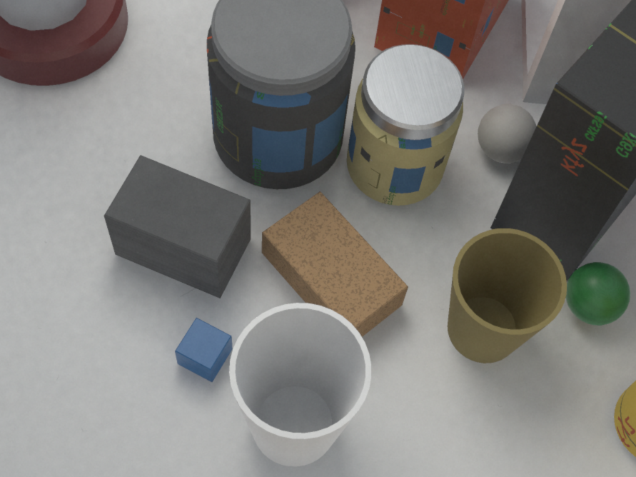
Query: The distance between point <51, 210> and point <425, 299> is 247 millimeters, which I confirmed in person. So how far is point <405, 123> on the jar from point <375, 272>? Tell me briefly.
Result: I get 94 millimeters.
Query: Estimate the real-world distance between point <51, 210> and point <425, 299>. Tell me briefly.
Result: It comes to 247 millimeters.
